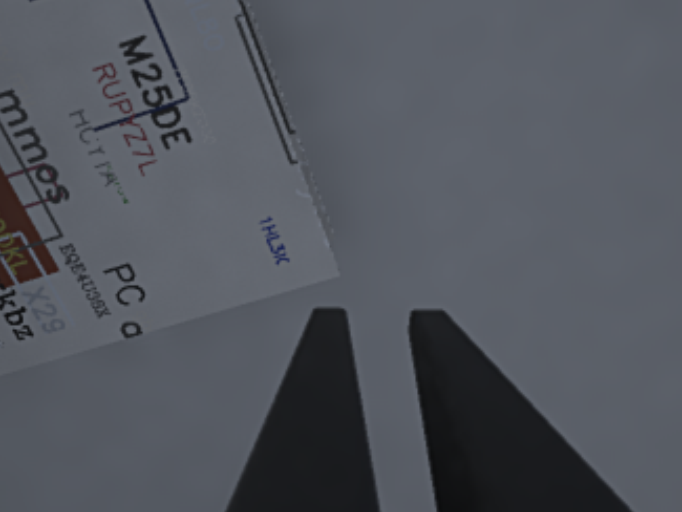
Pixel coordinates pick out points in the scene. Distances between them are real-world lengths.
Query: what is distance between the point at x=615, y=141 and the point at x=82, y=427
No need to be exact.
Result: approx 6 inches
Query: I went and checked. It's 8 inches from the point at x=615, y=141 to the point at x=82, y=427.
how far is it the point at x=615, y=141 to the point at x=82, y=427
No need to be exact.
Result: From what you told me, 8 inches.
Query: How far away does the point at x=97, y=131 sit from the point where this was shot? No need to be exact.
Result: Depth: 7 inches.
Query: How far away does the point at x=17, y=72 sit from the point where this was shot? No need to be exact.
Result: It's 7 inches away.
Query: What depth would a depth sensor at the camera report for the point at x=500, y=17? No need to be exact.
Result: Depth: 8 inches.
